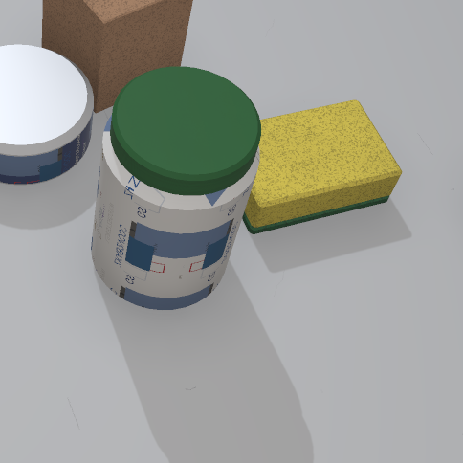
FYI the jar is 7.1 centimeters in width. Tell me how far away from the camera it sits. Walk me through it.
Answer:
Real span ≈ 7.1 cm (from the question)
Edge pixels: (99, 180), (248, 196)
Span in pixels = √((248 - 99)² + (196 - 180)²) = 150 px
Focal length ≈ 970 px
Depth = focal length × real span / span in pixels = 970 × 7.1 / 150 = 45.9 cm
